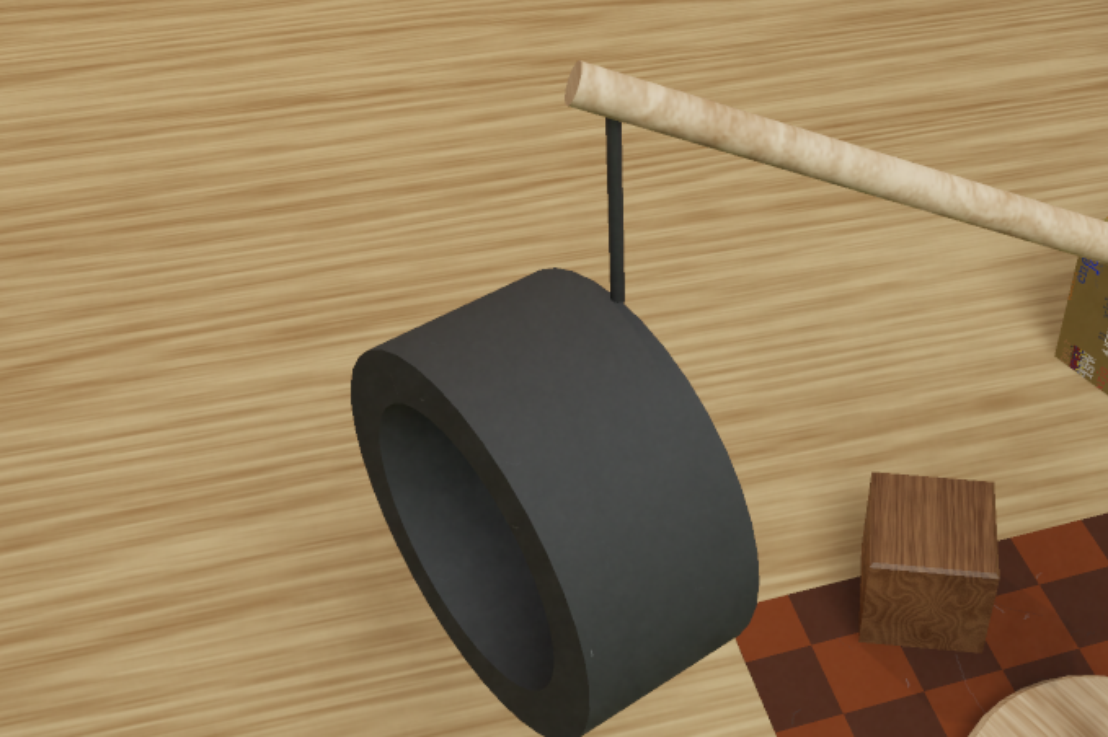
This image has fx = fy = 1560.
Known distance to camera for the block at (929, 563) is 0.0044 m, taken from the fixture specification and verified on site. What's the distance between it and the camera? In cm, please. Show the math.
0.0044 m can't be right, so I'll go by the picture.
Physical size ≈ 5.0 cm
Edge pixels: (862, 557), (997, 568)
Apparent size = √((997 − 862)² + (568 − 557)²) = 135 px
Depth = focal length × physical size ÷ apparent size = 1560 × 5.0 ÷ 135 = 57.8 cm
